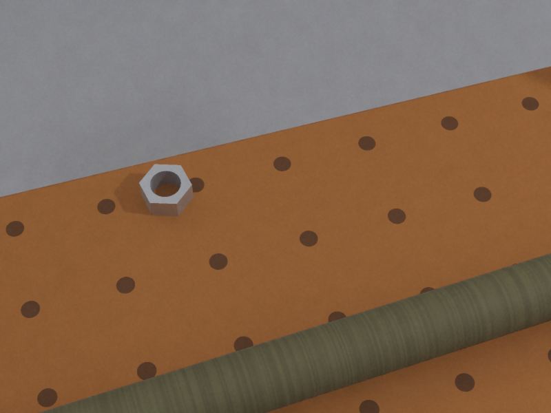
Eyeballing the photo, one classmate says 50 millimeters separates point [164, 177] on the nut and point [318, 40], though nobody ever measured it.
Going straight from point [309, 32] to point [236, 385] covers 1323 millimeters.
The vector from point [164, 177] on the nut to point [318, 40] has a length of 1230 millimeters.
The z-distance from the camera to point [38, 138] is 1556 millimeters.
